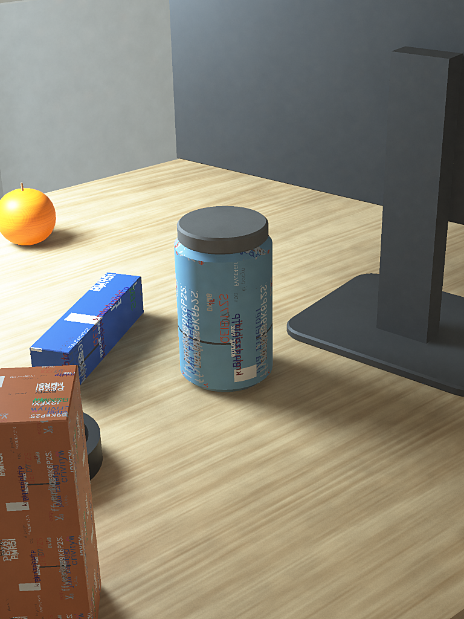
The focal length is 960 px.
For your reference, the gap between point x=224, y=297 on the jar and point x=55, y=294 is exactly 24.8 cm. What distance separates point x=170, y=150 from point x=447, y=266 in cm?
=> ~157 cm.
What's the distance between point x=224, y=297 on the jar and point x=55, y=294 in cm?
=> 24.8 cm.
